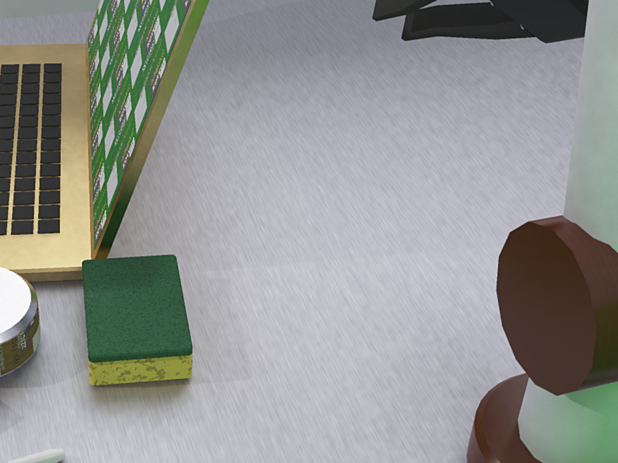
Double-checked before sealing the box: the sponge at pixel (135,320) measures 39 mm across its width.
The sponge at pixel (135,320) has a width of 39 mm.
